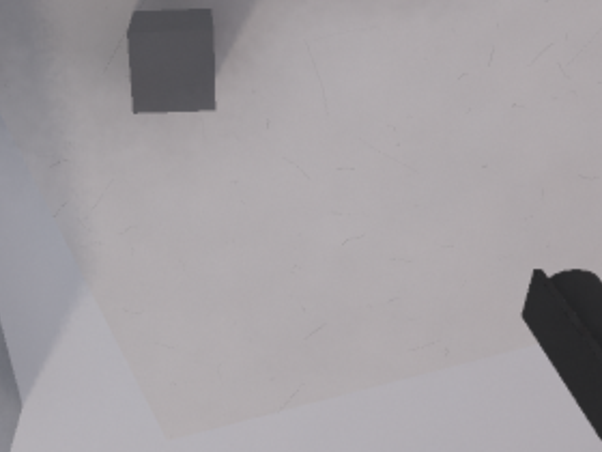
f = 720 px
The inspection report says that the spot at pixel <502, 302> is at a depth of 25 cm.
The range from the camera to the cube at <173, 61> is 17 cm.
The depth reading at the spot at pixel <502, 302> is 25 cm.
